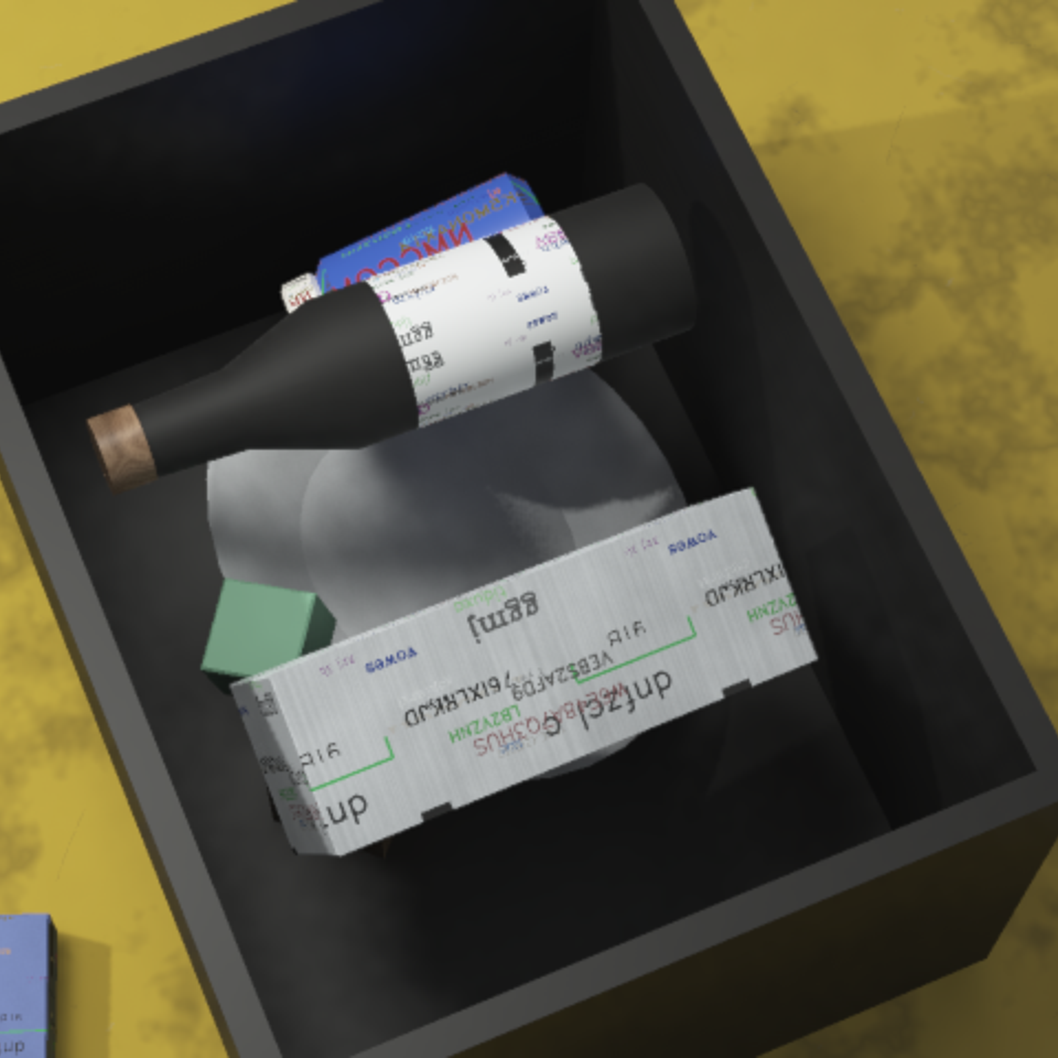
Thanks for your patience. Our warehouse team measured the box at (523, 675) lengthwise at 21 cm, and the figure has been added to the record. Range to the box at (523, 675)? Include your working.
True size ≈ 21.0 cm (from the question)
Edges: (264, 778), (786, 575)
Size in the image = sqrt((786 - 264)^2 + (778 - 575)^2) = 560 px
Focal length ≈ 3020 px
Distance from the camera = focal length * true size / size in the image = 3020 * 21.0 / 560 = 113.2 cm
